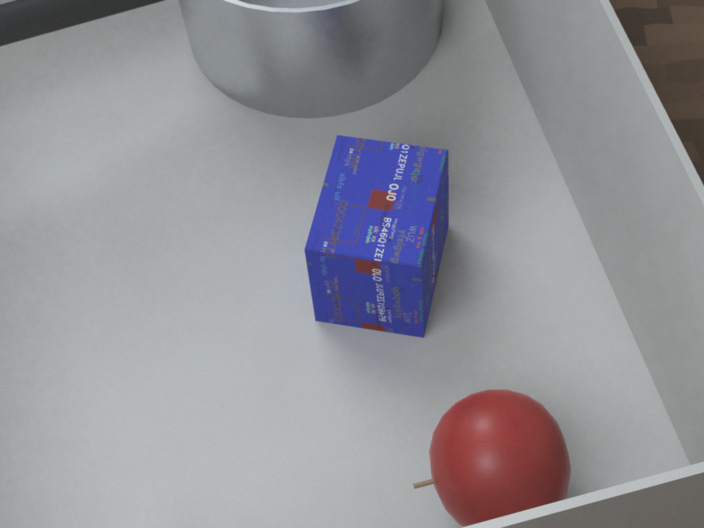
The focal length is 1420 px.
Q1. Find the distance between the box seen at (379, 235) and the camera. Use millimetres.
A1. 732 mm

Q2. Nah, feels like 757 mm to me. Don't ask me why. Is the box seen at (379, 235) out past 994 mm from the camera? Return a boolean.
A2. False

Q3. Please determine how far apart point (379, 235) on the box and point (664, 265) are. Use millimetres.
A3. 145 mm

